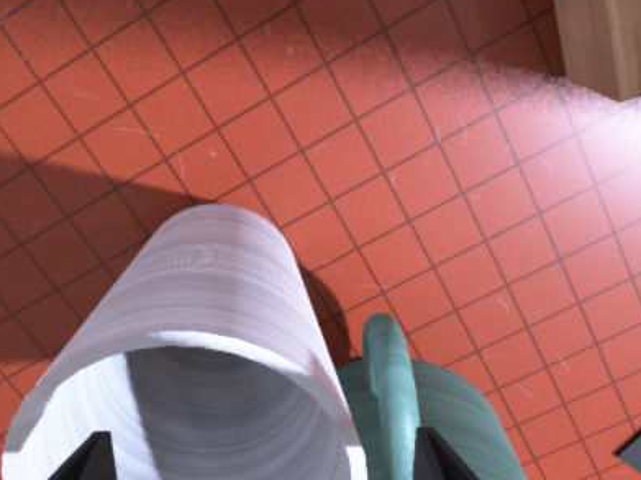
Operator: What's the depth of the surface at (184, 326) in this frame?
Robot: Measured from the camera, the surface at (184, 326) is 12.5 cm away.
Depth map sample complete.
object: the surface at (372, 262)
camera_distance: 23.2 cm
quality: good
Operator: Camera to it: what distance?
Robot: The scene depth at the surface at (372, 262) is 23.2 cm.
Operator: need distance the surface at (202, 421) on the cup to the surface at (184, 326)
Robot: The direct distance between the surface at (202, 421) on the cup and the surface at (184, 326) works out to 8.4 cm.
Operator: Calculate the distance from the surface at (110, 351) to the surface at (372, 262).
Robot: The Euclidean distance from the surface at (110, 351) to the surface at (372, 262) measures 12.2 cm.
